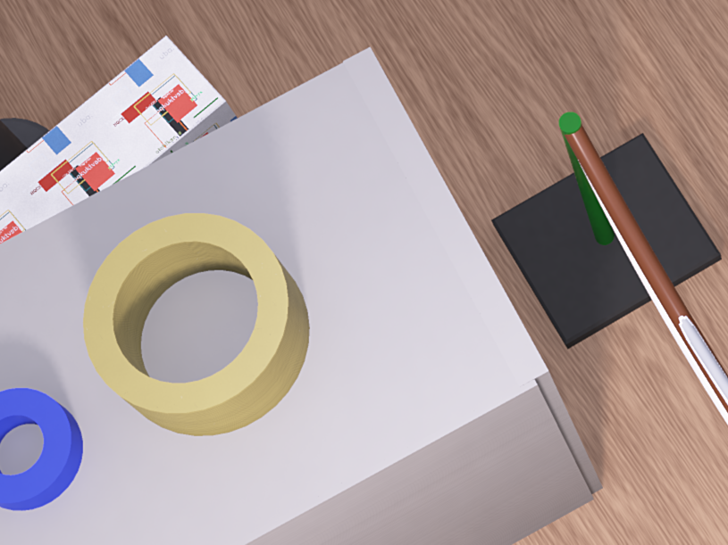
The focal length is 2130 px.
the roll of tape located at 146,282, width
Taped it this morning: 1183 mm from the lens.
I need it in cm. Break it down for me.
Depth ≈ 118.3 cm, as given
Endpoints: (117, 245), (277, 404)
Apparent size = √((277 - 117)² + (404 - 245)²) = 226 px
Physical size = depth · apparent size / focal length = 118.3 · 226 / 2130 = 12.6 cm
